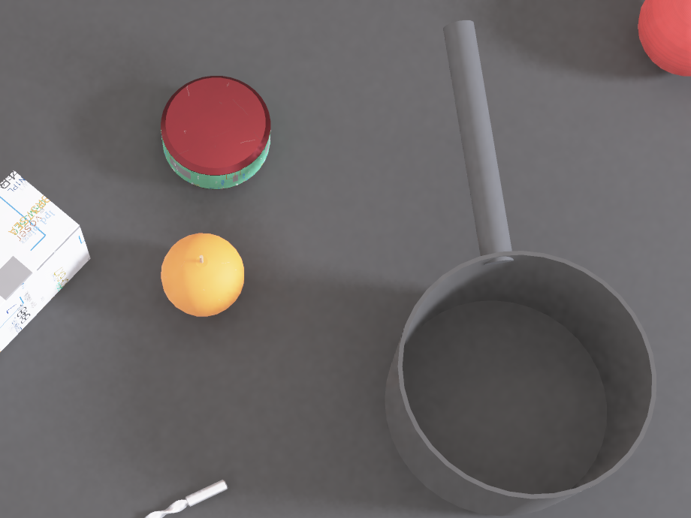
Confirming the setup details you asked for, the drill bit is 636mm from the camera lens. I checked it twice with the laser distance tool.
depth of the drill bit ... 636mm.
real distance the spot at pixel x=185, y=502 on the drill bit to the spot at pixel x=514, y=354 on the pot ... 199mm.
